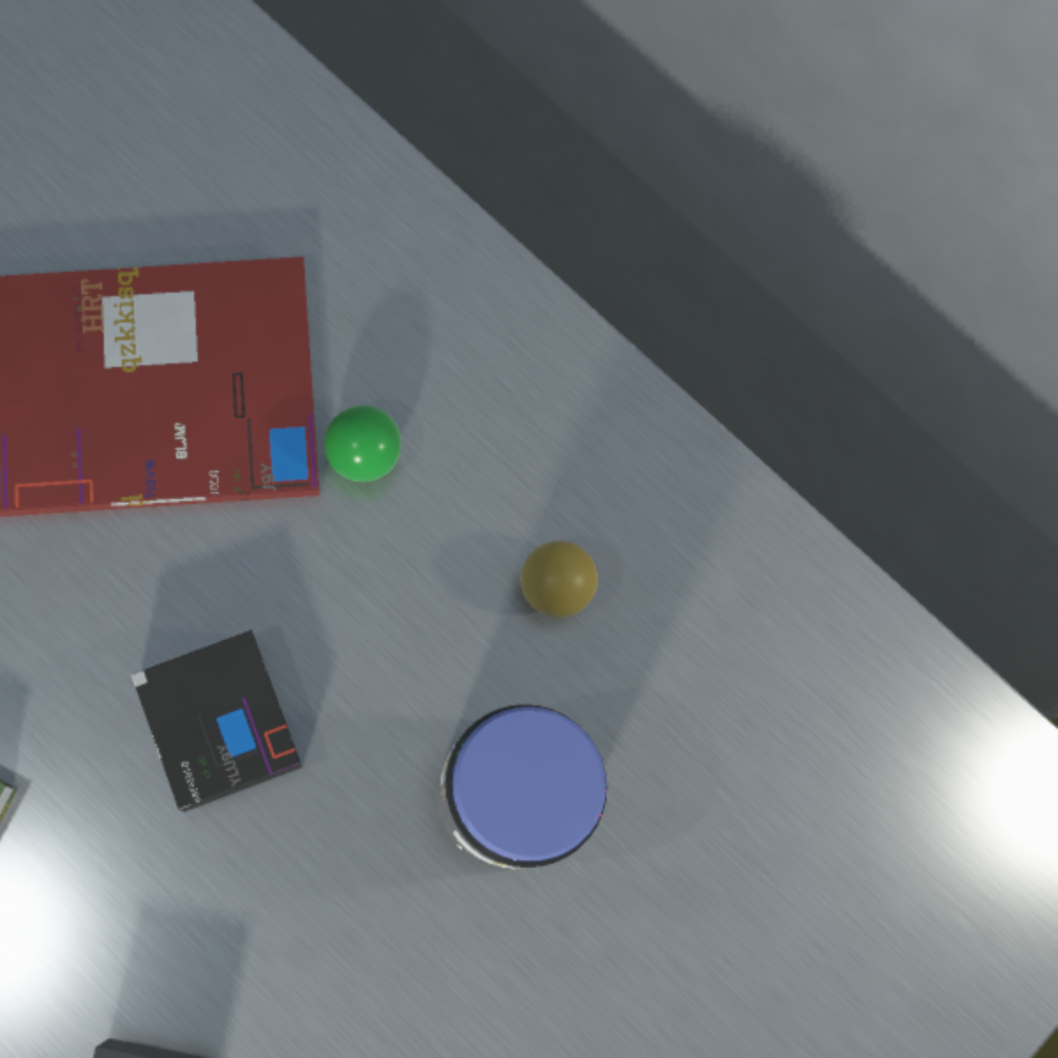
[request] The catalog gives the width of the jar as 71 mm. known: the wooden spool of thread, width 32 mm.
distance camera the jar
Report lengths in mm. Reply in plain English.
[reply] It's 659 mm away.
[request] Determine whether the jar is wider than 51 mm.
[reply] yes
